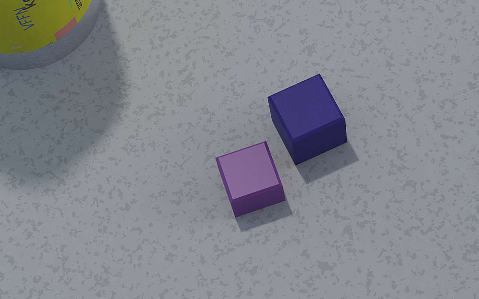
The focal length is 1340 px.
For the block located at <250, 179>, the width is 2 centimeters.
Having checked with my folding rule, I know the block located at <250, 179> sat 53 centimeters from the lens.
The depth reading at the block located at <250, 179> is 53 centimeters.
